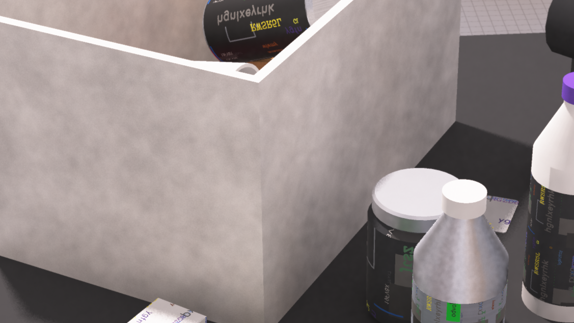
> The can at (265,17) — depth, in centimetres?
Around 134.6 cm.
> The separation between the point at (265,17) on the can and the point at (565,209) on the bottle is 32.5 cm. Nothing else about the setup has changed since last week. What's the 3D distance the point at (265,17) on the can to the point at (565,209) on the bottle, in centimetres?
32.5 cm.
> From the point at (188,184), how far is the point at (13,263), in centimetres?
Around 21 cm.
